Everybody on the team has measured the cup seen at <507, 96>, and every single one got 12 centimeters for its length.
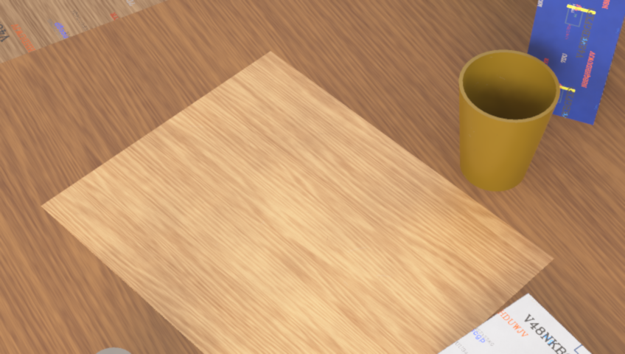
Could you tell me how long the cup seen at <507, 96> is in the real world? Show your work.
Actual size = 12.0 cm (from the question)
There's nothing to calculate: the length is 12.0 cm.
